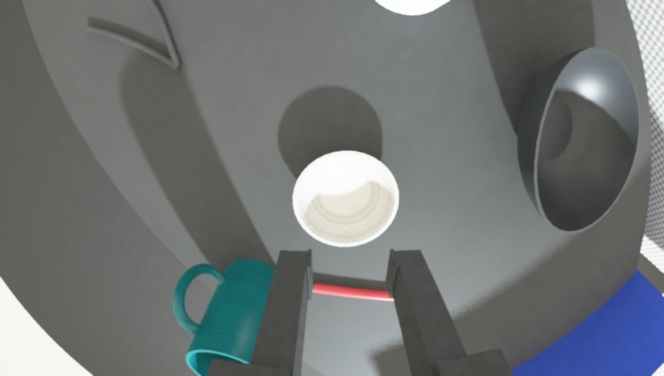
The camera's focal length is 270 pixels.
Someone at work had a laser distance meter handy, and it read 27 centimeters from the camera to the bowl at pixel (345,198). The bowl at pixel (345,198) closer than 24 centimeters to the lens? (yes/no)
No
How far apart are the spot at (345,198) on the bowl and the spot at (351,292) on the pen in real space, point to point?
13 centimeters
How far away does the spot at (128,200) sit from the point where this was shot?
28 centimeters
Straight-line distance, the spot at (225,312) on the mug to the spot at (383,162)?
21 centimeters
